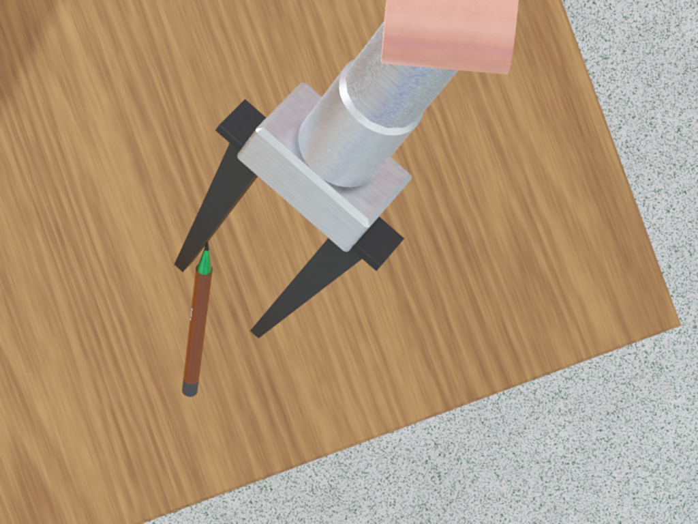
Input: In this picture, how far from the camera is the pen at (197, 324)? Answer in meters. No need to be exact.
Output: 1.2
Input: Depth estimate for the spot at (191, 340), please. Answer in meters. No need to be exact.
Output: 1.2
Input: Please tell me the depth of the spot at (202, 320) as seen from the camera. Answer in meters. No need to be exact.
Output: 1.2
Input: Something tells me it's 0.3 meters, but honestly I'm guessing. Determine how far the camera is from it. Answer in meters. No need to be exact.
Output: 1.2
